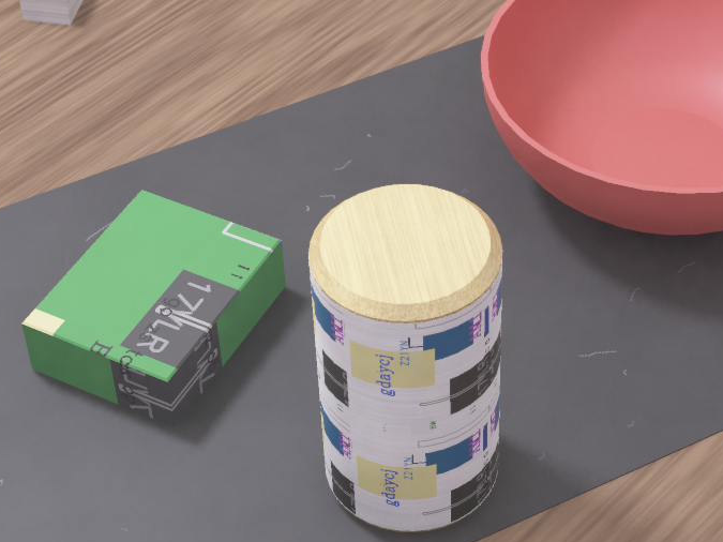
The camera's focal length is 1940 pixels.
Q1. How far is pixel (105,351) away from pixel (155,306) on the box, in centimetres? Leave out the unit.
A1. 2.9

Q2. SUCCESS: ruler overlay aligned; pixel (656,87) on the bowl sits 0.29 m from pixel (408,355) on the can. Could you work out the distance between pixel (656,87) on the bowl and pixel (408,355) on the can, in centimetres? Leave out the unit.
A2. 29

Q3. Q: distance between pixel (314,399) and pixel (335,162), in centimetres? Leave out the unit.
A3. 14

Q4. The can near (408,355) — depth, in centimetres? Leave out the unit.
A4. 64.9

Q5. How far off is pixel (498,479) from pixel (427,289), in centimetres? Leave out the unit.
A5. 12.6

